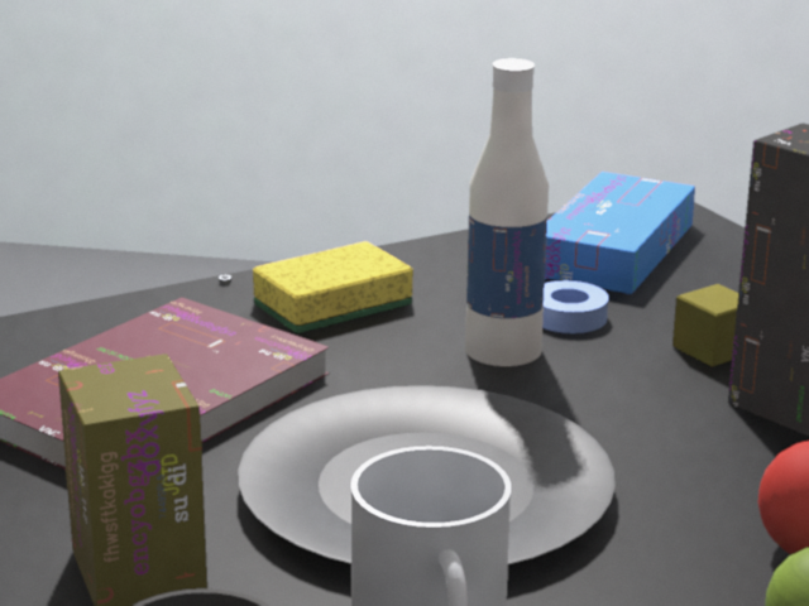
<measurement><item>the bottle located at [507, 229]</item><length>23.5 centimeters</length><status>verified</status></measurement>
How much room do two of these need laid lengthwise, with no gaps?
That comes to 47 centimeters.
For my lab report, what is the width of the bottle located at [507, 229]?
5.8 centimeters
